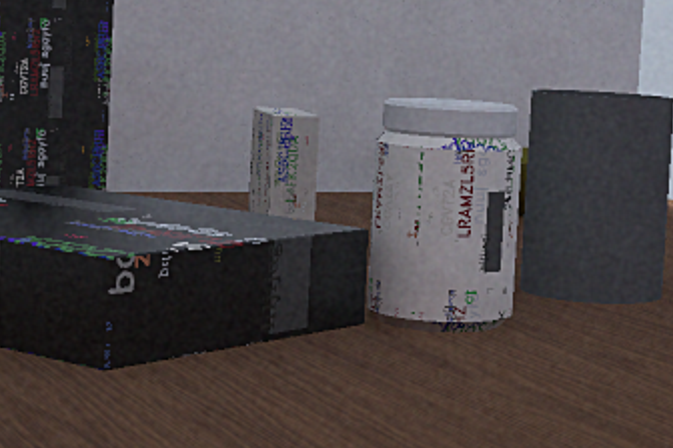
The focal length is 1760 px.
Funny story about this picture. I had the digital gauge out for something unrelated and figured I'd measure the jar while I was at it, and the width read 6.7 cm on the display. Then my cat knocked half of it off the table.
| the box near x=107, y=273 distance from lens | 69.2 cm. |
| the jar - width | 6.7 cm. |
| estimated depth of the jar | 81.4 cm. |
